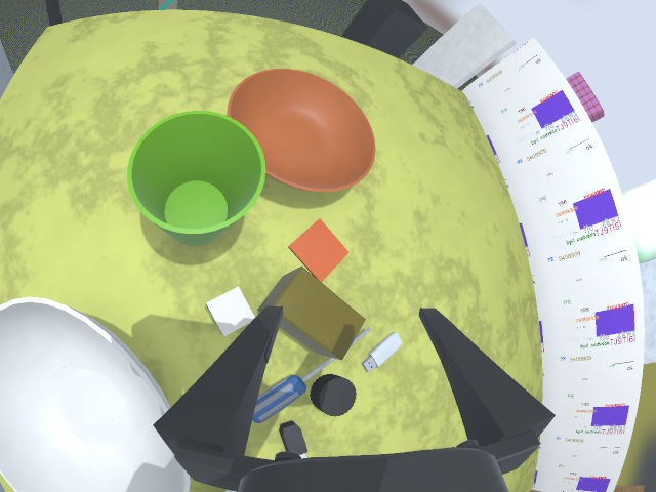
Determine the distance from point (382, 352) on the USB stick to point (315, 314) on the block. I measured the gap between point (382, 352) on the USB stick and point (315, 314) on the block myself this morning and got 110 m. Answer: 110 m can't be right. It looks like about 110 mm.
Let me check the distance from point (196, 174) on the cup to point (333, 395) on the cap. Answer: About 225 mm.
